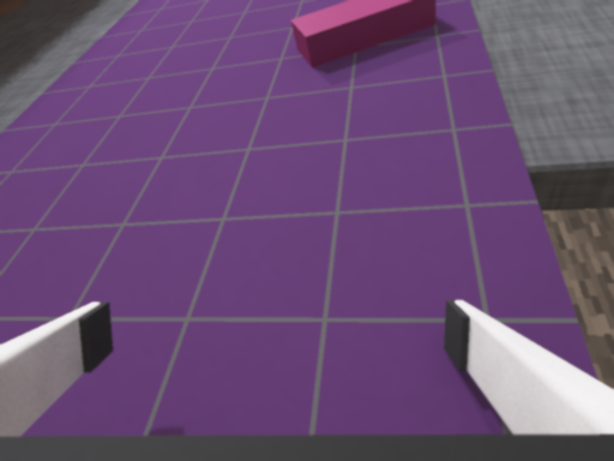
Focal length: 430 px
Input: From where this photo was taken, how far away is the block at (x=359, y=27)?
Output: 29 centimeters.
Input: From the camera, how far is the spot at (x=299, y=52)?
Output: 32.1 centimeters.
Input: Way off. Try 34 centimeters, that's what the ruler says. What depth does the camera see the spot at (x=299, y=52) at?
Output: 34 centimeters.
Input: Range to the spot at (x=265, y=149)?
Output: 25.6 centimeters.
